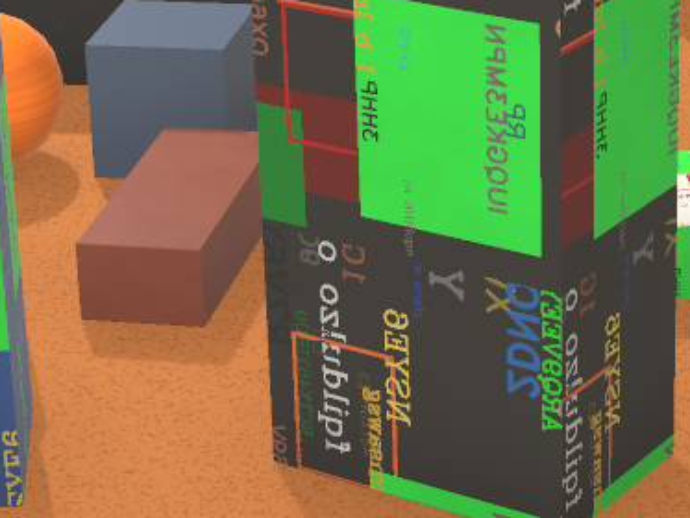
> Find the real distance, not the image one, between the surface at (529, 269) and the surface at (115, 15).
34 centimetres
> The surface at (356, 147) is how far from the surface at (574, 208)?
6 centimetres
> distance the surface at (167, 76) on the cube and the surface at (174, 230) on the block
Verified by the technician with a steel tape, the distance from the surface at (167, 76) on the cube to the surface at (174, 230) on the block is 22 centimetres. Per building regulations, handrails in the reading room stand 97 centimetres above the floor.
22 centimetres
